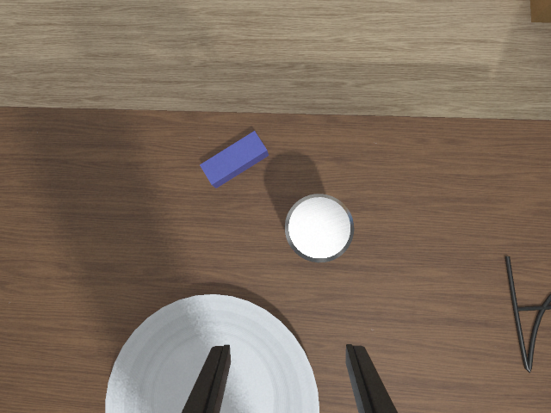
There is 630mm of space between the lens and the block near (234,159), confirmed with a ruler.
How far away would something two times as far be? 1260mm
